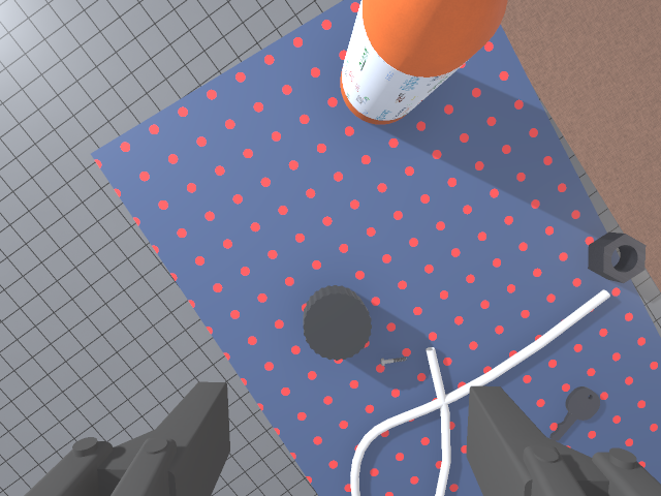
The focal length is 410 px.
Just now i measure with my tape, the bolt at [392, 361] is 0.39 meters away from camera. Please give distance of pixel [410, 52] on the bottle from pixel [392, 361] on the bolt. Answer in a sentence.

I get 0.275 meters.

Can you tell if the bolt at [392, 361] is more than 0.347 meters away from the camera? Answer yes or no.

Yes.

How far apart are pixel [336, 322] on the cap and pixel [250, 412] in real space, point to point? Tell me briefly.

0.129 meters

